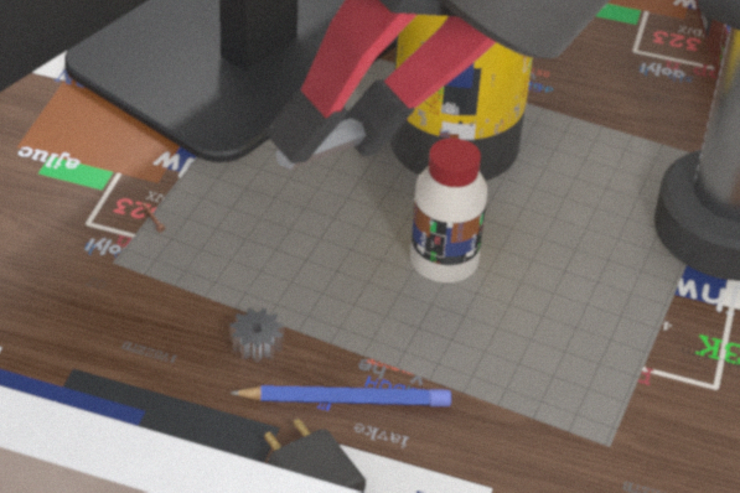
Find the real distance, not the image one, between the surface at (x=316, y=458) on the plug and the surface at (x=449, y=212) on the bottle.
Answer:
176 mm.
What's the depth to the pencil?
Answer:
944 mm.
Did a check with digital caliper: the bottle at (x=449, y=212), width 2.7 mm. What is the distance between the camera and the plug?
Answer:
898 mm.
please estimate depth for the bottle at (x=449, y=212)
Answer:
983 mm.
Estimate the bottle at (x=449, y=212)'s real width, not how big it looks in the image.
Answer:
Roughly 42 mm. The 2.7 mm figure must have the wrong number or unit.
